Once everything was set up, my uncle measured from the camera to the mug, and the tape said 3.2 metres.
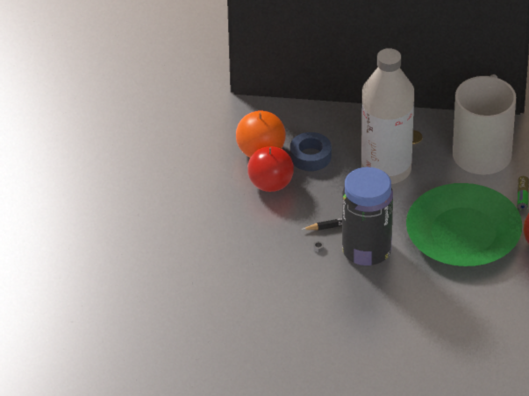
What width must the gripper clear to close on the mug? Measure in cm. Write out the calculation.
Depth = 320.0 cm (given)
Edges: (454, 122), (513, 125)
Span in the image = sqrt((513 - 454)**2 + (125 - 122)**2) = 59 px
Focal length ~ 2490 px
Physical span = depth * span in the image / focal length = 320.0 * 59 / 2490 = 7.6 cm
